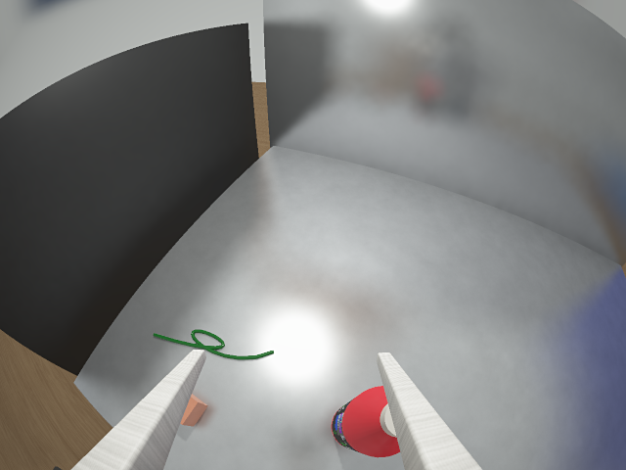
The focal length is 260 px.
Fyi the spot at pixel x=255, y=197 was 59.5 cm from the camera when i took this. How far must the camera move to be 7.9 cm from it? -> 51.6 cm
